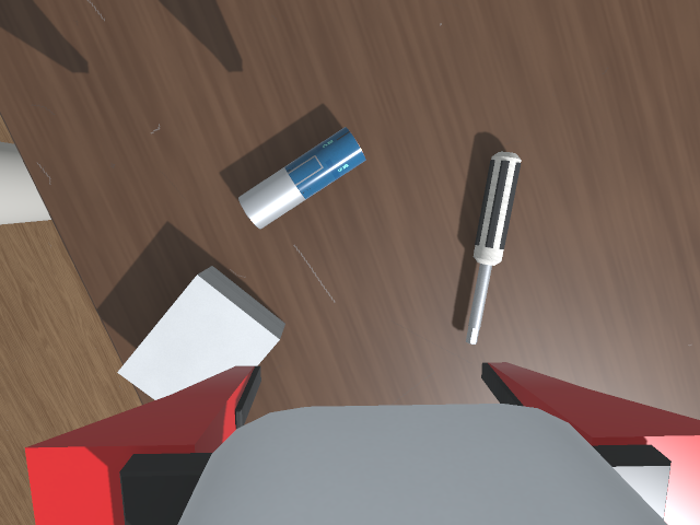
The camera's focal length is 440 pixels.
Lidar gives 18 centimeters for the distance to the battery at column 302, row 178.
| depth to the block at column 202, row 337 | 18.2 centimeters |
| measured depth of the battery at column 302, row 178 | 18 centimeters |
